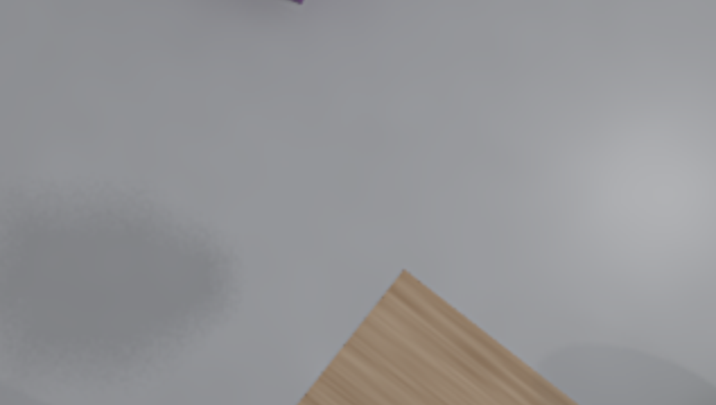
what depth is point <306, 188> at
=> About 33.2 centimetres
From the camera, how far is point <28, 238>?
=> About 33.4 centimetres
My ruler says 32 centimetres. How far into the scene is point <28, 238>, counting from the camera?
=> 32 centimetres
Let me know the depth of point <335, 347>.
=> About 32.1 centimetres
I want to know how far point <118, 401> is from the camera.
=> About 32.3 centimetres
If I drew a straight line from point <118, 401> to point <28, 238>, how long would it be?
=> About 6.3 centimetres
